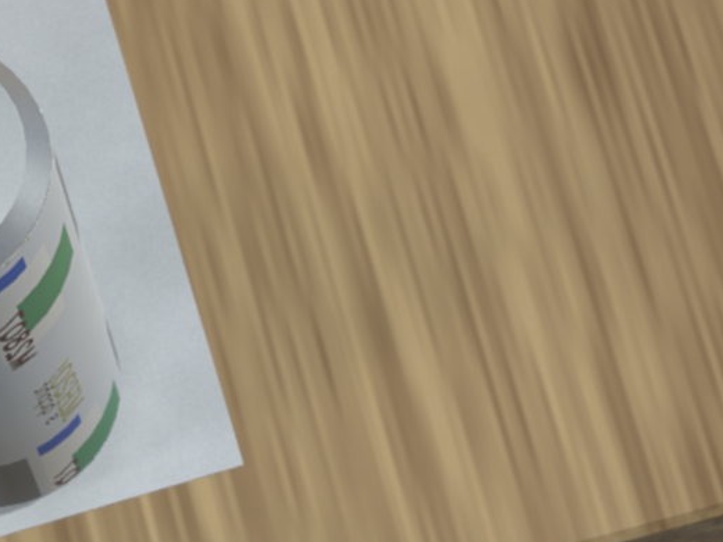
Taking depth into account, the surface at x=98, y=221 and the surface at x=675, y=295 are 5 inches apart.
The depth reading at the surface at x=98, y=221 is 32.3 inches.
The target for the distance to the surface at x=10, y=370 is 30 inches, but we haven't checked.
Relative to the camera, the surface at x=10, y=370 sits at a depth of 28.5 inches.
